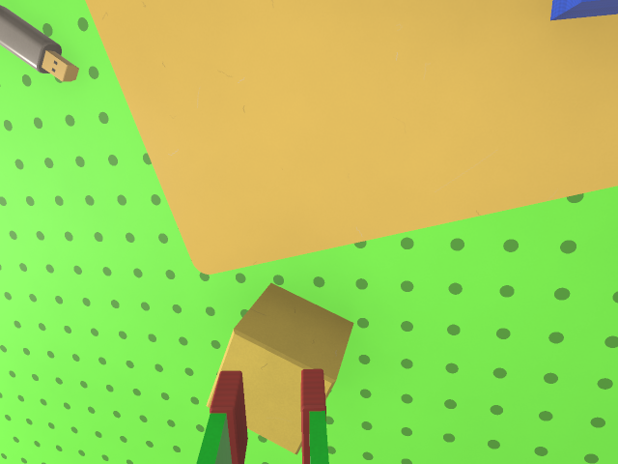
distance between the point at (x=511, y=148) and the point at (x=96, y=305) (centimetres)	22
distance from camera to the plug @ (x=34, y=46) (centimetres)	17
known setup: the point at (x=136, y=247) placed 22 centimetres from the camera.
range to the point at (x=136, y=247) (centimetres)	22
